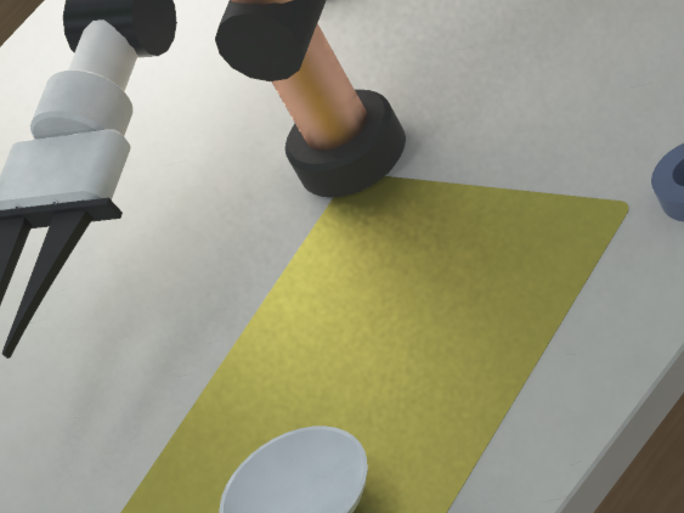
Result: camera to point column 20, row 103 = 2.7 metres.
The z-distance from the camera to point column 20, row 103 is 2.7 metres.
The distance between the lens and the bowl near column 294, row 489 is 2.18 metres.
